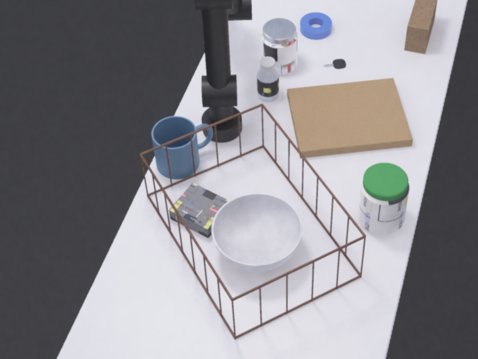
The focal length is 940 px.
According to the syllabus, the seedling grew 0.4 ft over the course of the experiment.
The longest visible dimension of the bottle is 0.3 ft.
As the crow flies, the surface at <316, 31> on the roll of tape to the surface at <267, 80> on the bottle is 0.7 ft.
